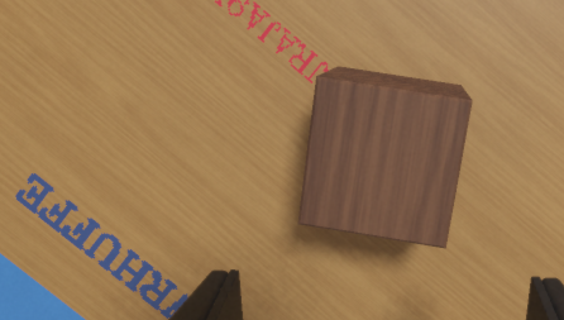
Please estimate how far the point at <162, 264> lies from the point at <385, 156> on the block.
~11cm
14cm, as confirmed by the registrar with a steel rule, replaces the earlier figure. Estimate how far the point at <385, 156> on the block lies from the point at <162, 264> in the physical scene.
14cm
